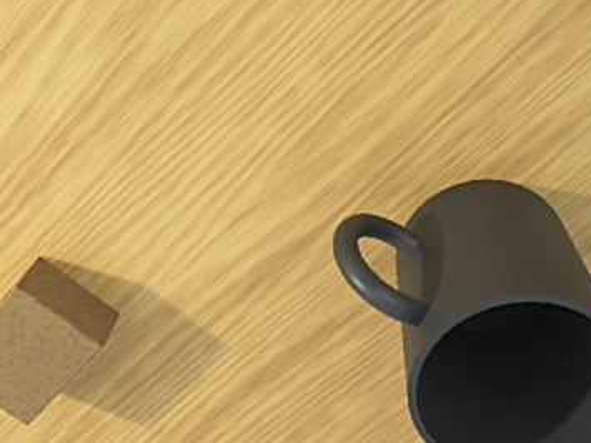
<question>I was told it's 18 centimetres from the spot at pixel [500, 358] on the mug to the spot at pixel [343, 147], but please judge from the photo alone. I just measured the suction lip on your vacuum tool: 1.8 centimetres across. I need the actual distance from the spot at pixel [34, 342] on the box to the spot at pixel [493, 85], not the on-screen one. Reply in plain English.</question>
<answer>Somewhere around 23.1 centimetres.</answer>
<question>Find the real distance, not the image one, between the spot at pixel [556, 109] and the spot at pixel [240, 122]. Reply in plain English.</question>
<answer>Roughly 13.5 centimetres.</answer>
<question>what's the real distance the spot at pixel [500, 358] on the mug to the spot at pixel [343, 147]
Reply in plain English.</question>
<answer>About 11.8 centimetres.</answer>
